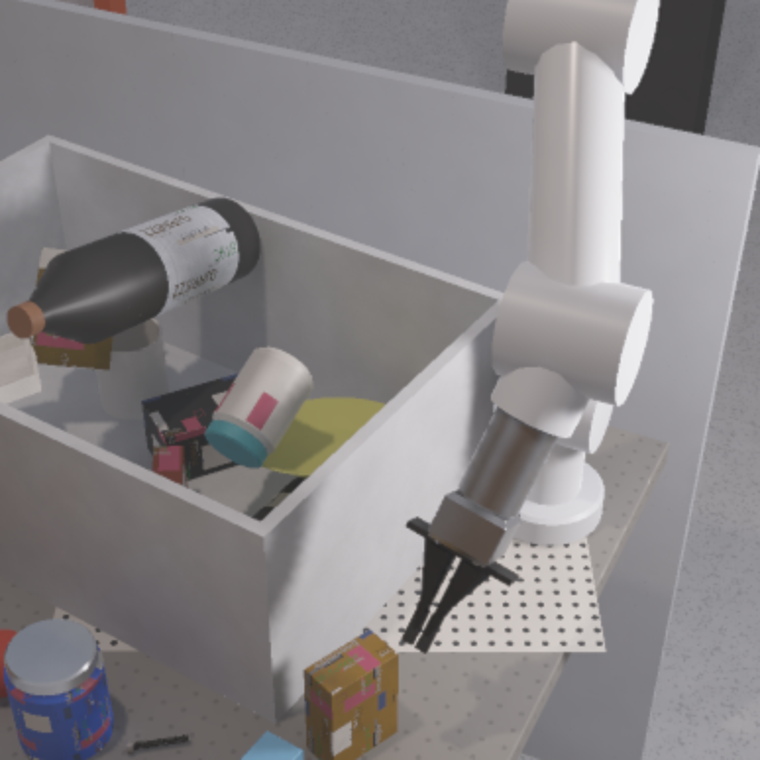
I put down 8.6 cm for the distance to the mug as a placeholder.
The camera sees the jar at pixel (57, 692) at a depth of 113 cm.
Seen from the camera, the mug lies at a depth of 150.8 cm.
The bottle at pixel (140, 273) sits 131.6 cm from the camera.
